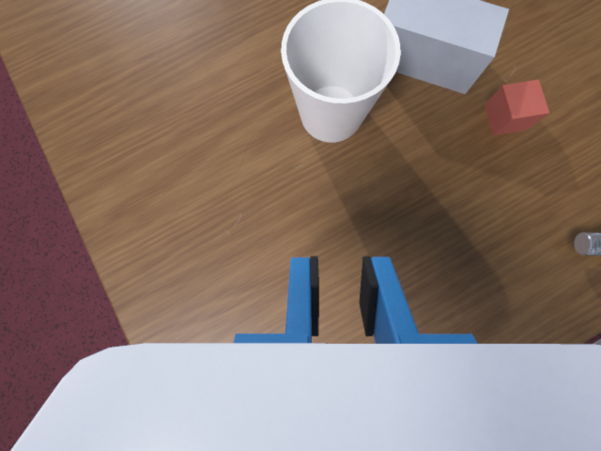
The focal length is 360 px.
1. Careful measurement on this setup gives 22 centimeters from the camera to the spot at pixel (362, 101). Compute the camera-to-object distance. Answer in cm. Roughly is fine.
It's 22 centimeters away.
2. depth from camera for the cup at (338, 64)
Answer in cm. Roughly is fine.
The depth is 28 centimeters.
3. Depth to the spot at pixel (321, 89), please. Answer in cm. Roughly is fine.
31 centimeters.
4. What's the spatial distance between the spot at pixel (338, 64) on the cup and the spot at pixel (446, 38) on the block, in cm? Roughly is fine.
I get 8 centimeters.
